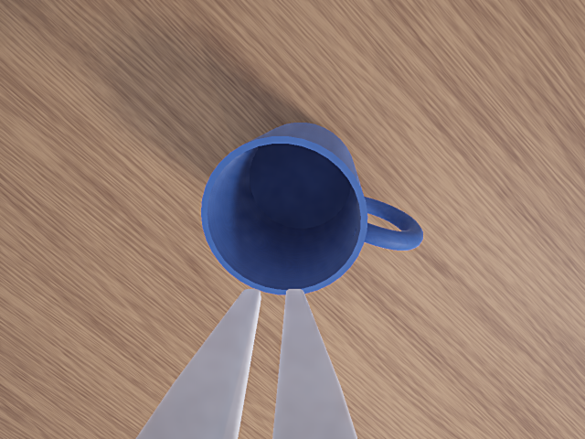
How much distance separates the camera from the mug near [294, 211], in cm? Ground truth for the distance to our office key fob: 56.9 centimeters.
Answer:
25cm
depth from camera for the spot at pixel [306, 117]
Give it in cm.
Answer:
23.1cm
